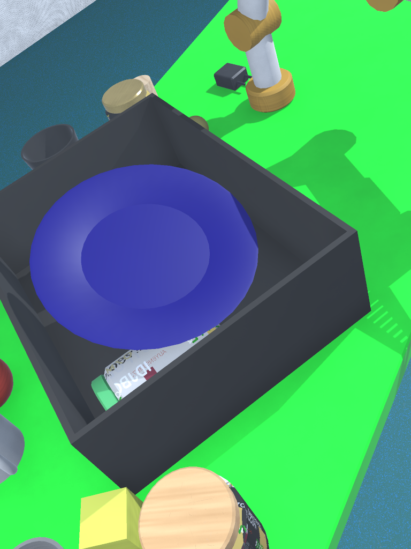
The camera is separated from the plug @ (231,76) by 92.6 cm.
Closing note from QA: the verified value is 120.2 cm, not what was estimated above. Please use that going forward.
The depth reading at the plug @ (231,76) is 120.2 cm.
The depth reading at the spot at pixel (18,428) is 82.2 cm.
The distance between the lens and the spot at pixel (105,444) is 61.8 cm.
